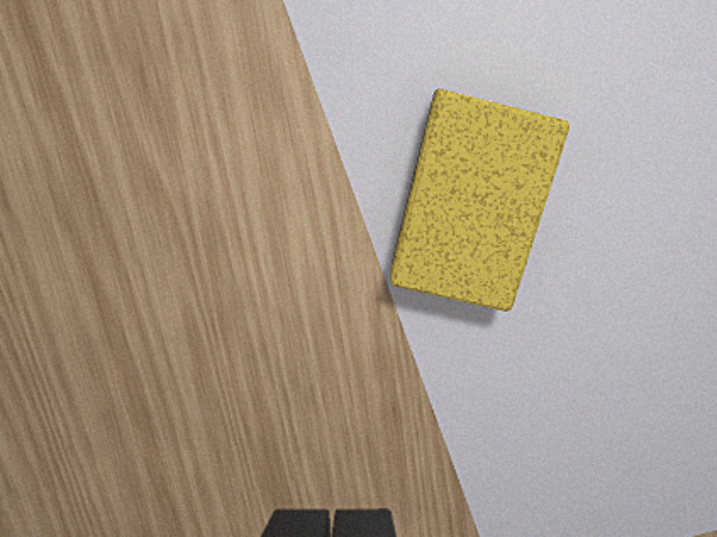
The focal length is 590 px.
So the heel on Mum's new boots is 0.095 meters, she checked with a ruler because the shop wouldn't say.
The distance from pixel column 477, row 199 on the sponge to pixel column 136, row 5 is 0.184 meters.
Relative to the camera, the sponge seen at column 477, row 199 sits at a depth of 0.274 meters.
